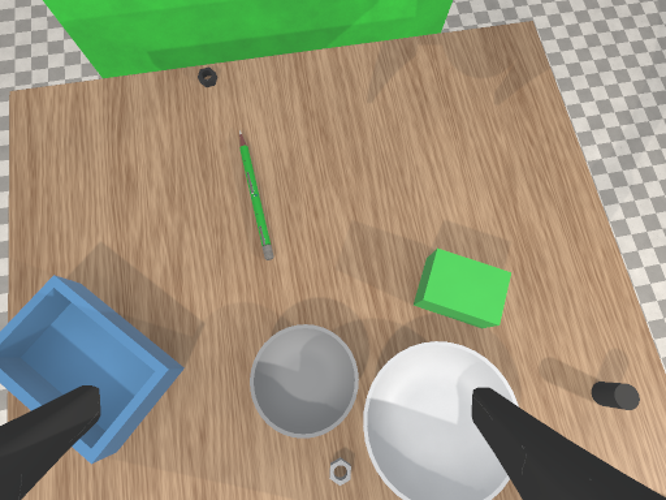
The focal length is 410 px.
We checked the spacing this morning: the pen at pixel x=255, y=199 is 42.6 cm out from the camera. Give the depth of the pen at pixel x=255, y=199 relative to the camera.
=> 42.6 cm
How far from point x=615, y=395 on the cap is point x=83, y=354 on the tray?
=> 48.9 cm
